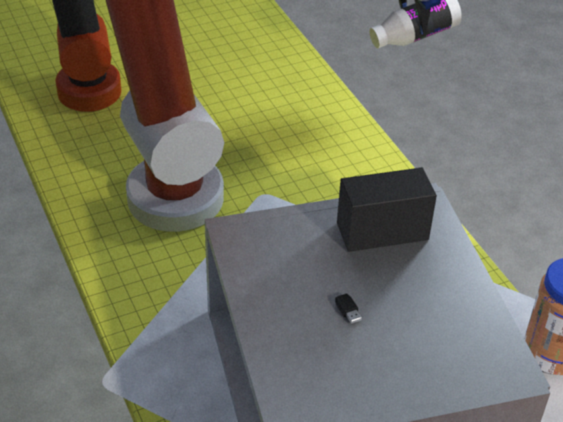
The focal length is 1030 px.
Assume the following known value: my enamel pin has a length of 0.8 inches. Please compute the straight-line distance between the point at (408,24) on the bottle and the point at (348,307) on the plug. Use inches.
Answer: 19.7
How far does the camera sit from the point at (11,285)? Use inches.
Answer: 99.7
